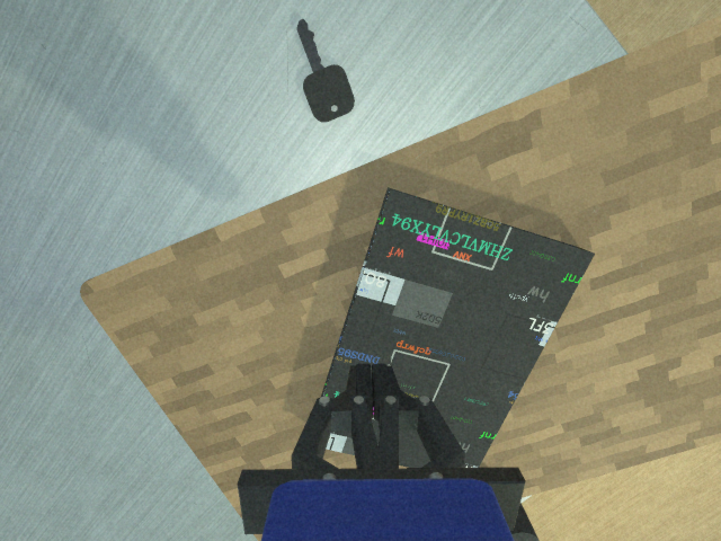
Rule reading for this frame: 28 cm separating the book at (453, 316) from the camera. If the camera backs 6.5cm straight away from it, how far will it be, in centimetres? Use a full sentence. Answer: It works out to 34.5cm.
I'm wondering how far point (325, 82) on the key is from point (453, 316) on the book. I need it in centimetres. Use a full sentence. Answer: The vector from point (453, 316) on the book to point (325, 82) on the key has a length of 20.7cm.
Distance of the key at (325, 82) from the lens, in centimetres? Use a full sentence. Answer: Relative to the camera, the key at (325, 82) sits at a depth of 23.8cm.
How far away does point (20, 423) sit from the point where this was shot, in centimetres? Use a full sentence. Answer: The depth of point (20, 423) is 33.6cm.
